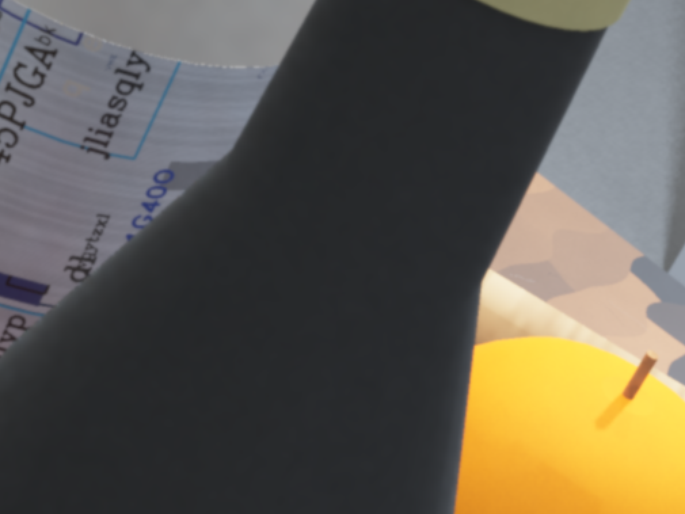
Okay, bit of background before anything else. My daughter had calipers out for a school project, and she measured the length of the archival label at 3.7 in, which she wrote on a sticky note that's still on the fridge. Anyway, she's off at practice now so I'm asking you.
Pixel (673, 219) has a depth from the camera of 87.1 in.
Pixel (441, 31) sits 11.4 in from the camera.
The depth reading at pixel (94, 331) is 12.5 in.
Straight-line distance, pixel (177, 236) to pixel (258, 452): 1 in.
